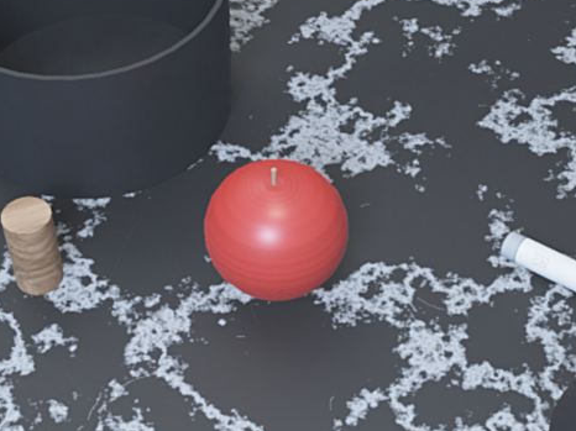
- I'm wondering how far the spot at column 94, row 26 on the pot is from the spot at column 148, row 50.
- 4.4 centimetres.
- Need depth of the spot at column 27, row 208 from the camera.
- 76.4 centimetres.
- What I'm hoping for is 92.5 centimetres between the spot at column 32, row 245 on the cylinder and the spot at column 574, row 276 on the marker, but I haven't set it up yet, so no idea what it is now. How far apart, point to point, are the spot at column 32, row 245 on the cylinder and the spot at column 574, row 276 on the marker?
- 28.7 centimetres.
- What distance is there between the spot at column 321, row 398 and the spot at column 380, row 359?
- 3.9 centimetres.
